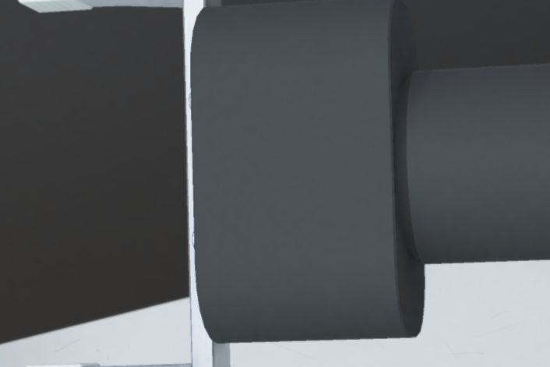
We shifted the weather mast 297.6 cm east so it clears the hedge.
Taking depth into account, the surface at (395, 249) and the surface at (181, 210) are 60 cm apart.
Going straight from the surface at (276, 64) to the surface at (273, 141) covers 1.9 cm.
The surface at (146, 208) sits 102 cm from the camera.
